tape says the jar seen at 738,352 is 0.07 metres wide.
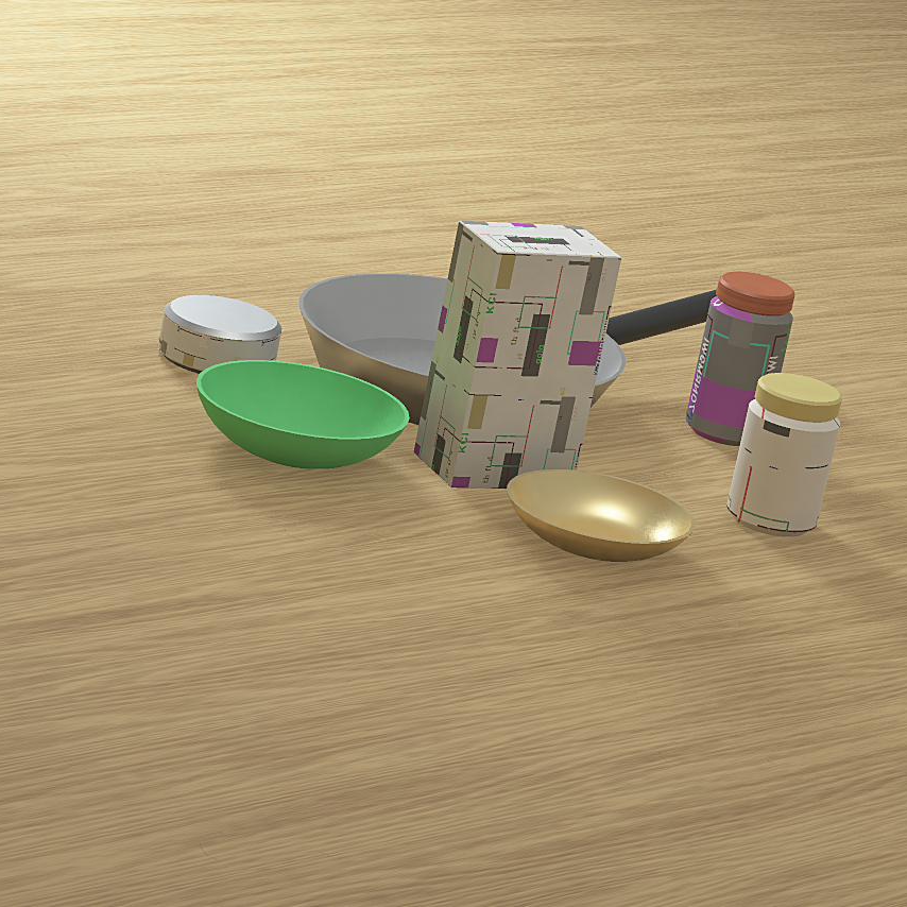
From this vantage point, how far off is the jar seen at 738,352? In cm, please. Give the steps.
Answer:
True size ≈ 7.0 cm (as stated)
Endpoints: (699, 349), (780, 367)
Size in the image = sqrt((780 - 699)^2 + (367 - 349)^2) = 83 px
Focal length ≈ 4340 px
Distance from the camera = focal length * true size / size in the image = 4340 * 7.0 / 83 = 366.0 cm
